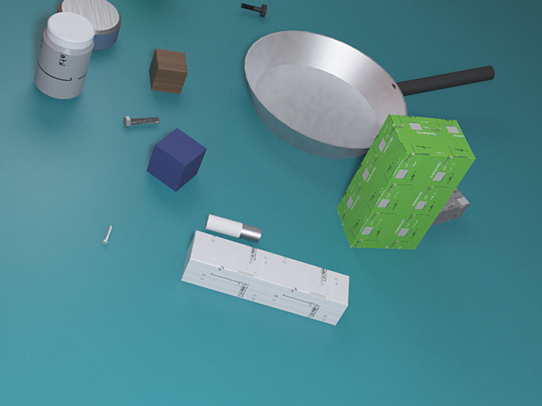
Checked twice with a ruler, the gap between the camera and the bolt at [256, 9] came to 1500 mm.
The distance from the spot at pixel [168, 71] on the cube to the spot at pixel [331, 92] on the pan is 271 mm.
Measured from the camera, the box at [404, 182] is 1146 mm away.
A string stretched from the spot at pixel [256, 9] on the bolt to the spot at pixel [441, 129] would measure 464 mm.
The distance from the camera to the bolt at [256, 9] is 1500 mm.
